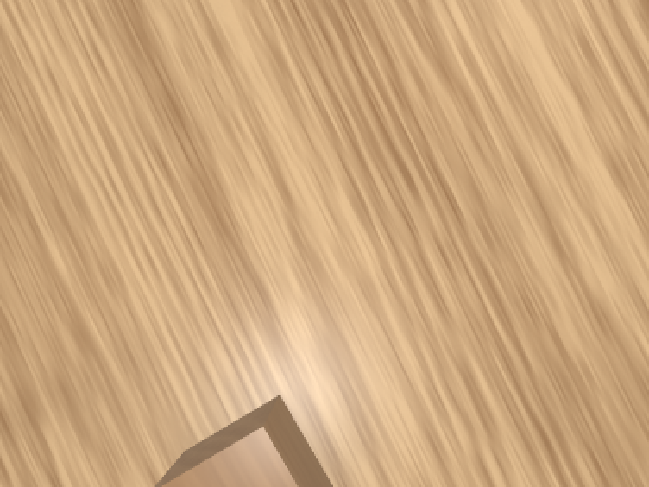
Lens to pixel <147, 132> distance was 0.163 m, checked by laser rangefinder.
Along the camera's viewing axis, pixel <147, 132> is 0.163 m out.
